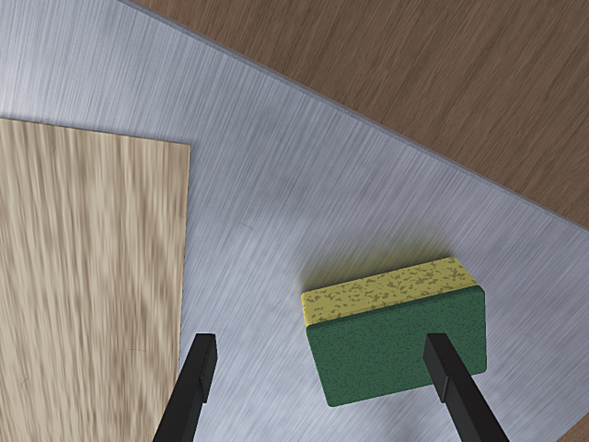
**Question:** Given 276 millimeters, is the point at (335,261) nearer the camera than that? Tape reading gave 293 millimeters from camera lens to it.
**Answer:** No

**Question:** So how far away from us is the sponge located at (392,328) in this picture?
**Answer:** 266 millimeters

